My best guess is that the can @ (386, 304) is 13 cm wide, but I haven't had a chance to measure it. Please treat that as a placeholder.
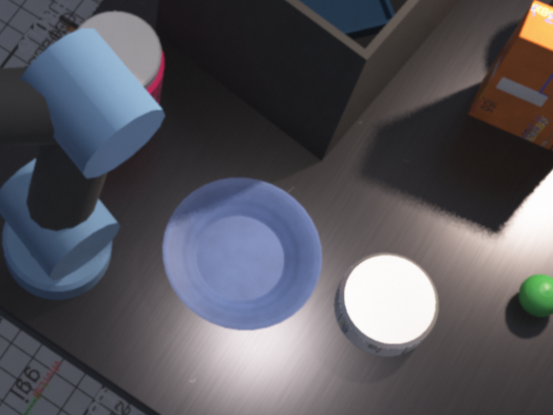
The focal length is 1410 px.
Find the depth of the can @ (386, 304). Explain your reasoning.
Actual size ≈ 8.4 cm
Opposite edges: (349, 268), (421, 340)
Size in pixels = √((421 - 349)² + (340 - 268)²) = 102 px
Distance = focal length · actual size / size in pixels = 1410 · 8.4 / 102 = 116.1 cm
